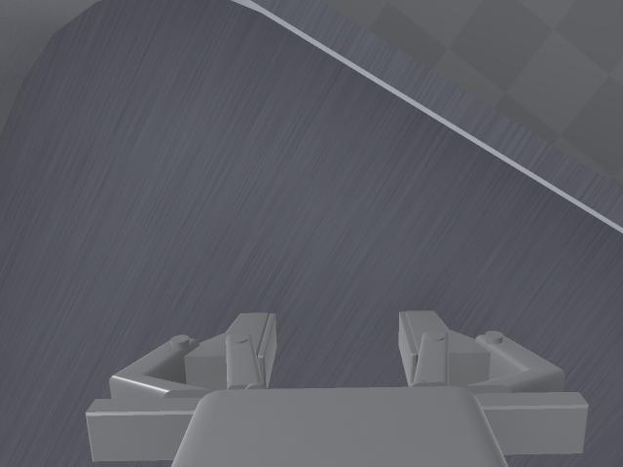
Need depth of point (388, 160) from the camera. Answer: About 16.1 cm from the camera.
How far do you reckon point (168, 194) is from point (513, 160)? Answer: Around 9.8 cm.
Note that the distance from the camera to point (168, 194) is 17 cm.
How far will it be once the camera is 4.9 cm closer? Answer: That comes to 12.1 cm.
